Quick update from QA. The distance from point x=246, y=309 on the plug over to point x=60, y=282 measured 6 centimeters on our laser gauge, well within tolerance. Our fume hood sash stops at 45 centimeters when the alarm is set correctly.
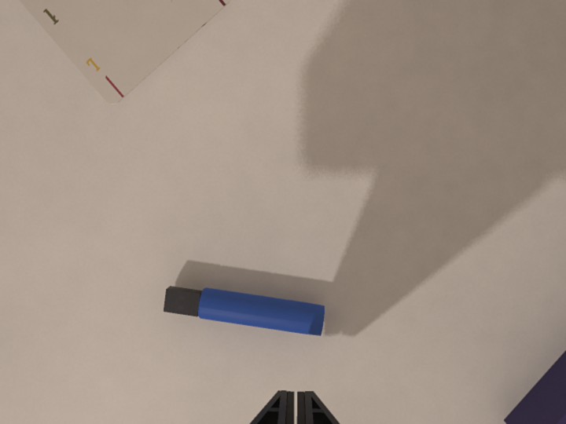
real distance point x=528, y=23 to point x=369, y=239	8 centimeters.
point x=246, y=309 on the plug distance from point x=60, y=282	6 centimeters.
